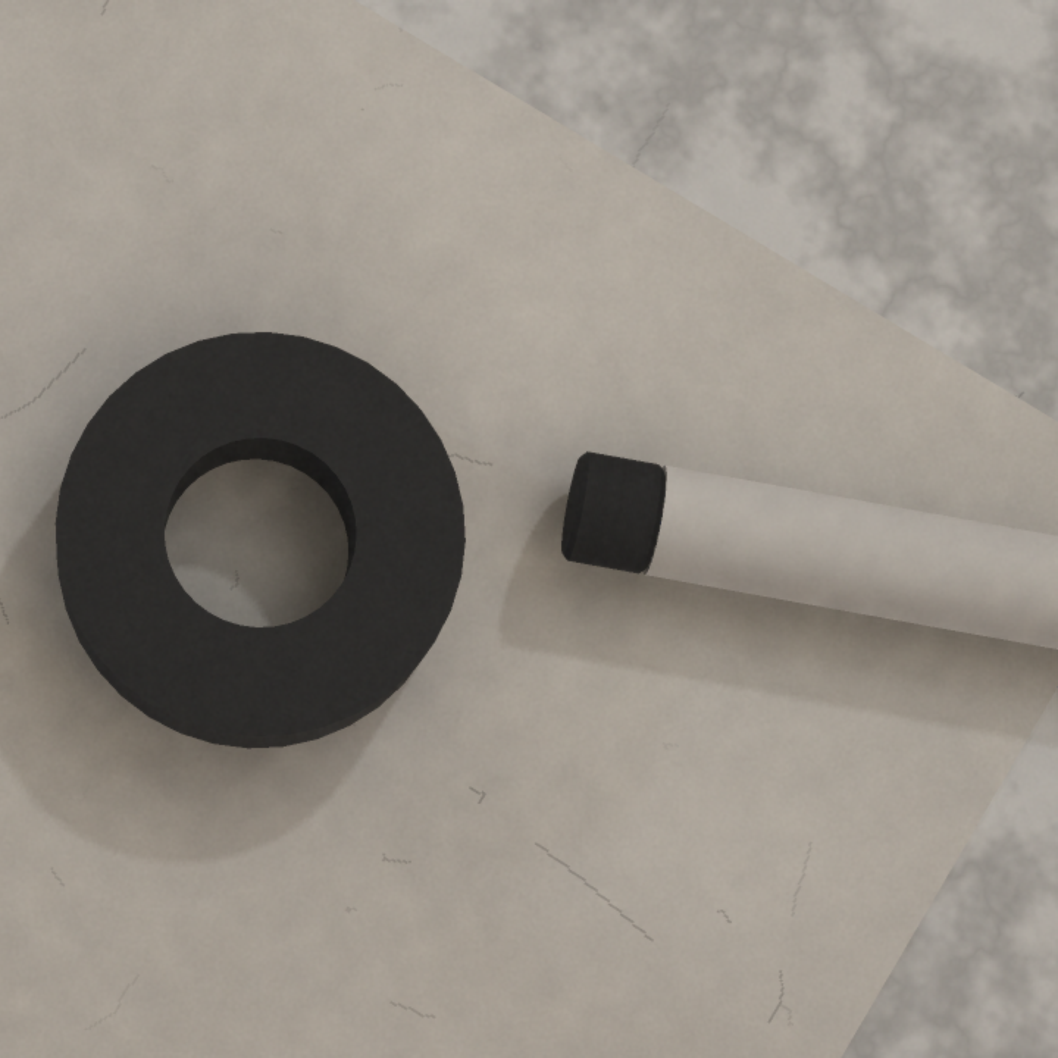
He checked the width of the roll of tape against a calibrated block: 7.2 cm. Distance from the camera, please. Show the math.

Real size ≈ 7.2 cm, as given
Edge pixels: (56, 540), (465, 540)
Size in the image = 465 - 56 = 409 px
Focal length ≈ 3420 px
Depth = focal length · real size / size in the image = 3420 · 7.2 / 409 = 60.2 cm
